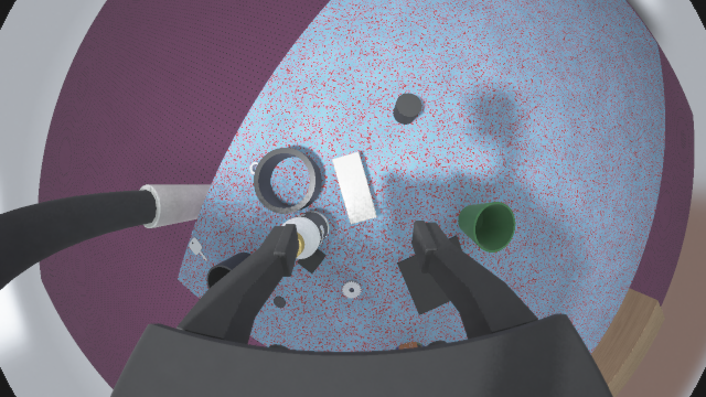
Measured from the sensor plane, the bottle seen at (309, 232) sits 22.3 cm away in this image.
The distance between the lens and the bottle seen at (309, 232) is 22.3 cm.
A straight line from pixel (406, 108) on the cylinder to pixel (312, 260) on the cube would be 20.7 cm long.
